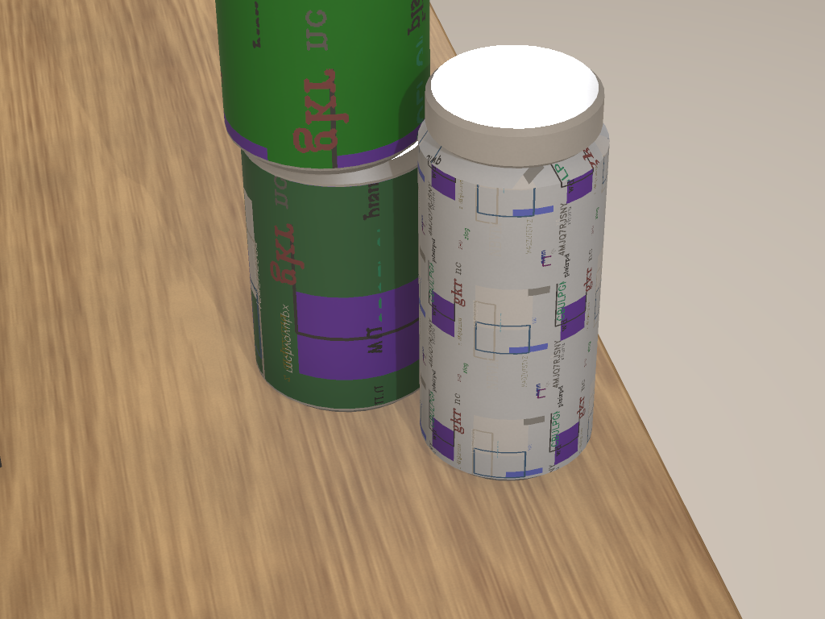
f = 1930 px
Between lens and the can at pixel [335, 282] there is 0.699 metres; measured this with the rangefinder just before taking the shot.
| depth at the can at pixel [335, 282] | 0.699 metres |
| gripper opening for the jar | 0.063 metres |
